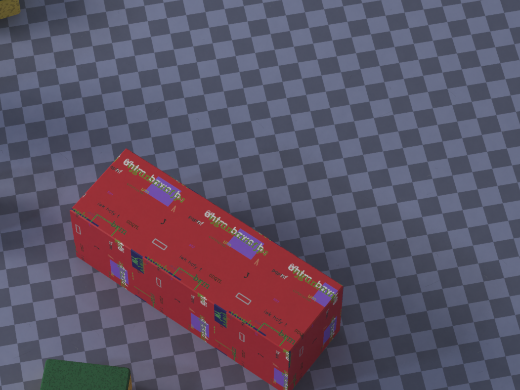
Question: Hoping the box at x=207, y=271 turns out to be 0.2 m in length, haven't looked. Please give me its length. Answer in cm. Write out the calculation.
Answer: Distance from the camera ~ 141.8 cm
Endpoints: (87, 190), (325, 347)
Size in pixels = sqrt((325 - 87)**2 + (347 - 190)**2) = 285 px
Focal length ~ 2000 px
True size = distance from the camera * size in pixels / focal length = 141.8 * 285 / 2000 = 20.2 cm
